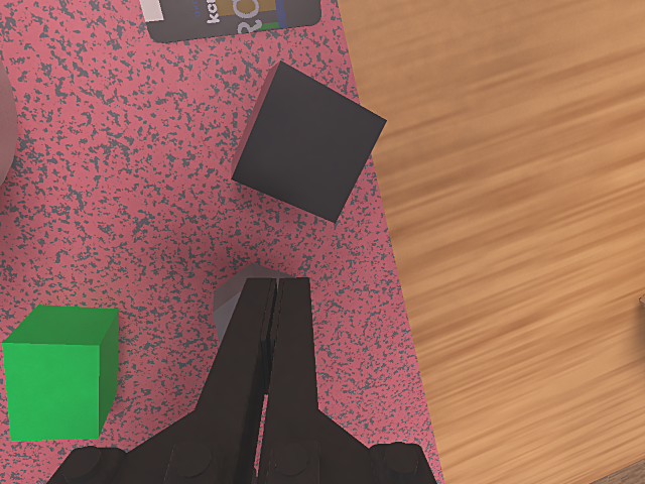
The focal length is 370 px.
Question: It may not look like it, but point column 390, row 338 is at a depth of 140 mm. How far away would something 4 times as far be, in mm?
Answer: 560

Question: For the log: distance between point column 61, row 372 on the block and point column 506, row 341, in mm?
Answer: 158

